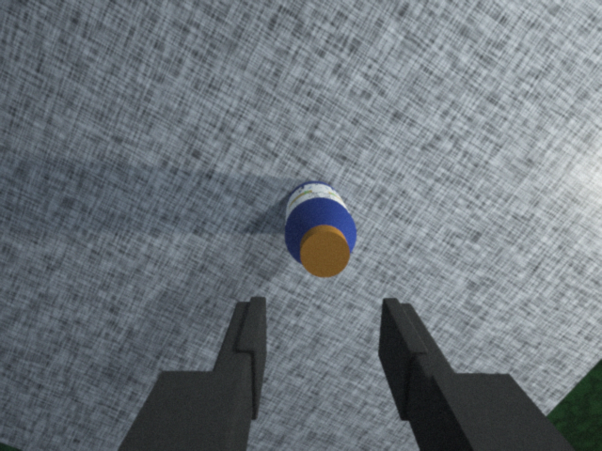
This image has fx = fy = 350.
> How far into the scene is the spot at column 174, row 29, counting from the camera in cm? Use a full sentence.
The spot at column 174, row 29 has a depth from the camera of 27.7 cm.
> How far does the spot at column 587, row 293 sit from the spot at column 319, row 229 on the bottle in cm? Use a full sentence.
A straight line from the spot at column 319, row 229 on the bottle to the spot at column 587, row 293 would be 32 cm long.
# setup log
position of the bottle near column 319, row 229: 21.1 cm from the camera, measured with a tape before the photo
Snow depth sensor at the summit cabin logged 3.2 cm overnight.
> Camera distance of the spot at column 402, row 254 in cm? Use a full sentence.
The camera is separated from the spot at column 402, row 254 by 33.7 cm.
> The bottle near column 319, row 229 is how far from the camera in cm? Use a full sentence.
The scene depth at the bottle near column 319, row 229 is 21.1 cm.
